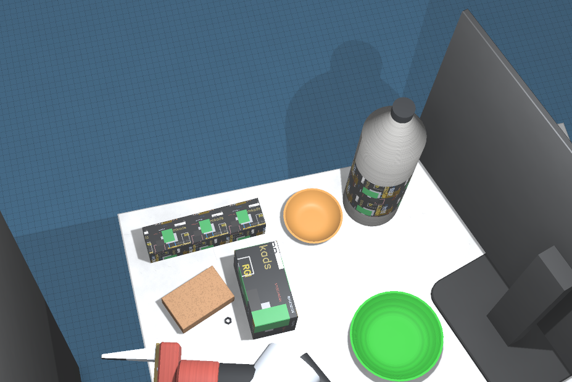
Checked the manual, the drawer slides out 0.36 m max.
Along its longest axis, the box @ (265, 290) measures 0.13 m.
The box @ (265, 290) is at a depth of 1.54 m.
